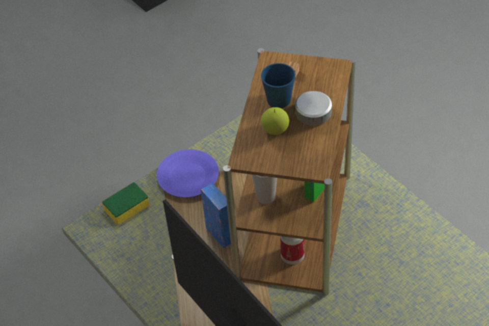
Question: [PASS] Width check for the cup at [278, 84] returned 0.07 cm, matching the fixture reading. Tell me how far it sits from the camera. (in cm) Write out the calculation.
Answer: 0.07 cm can't be right, so I'll go by the picture.
Real size ≈ 6.8 cm
Edges: (263, 85), (293, 85)
Size in the image = 293 − 263 = 30 px
Focal length ≈ 960 px
Depth = focal length × real size ÷ size in the image = 960 × 6.8 ÷ 30 = 217.6 cm
